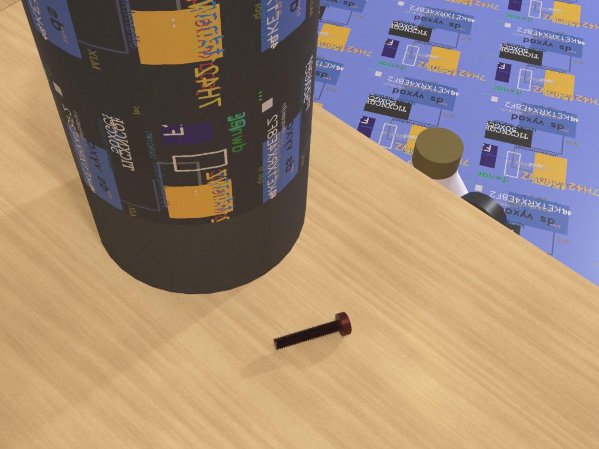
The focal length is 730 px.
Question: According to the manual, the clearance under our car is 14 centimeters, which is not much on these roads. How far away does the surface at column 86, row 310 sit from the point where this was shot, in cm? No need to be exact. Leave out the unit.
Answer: 24

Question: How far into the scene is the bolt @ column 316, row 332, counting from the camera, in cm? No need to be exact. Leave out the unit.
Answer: 23

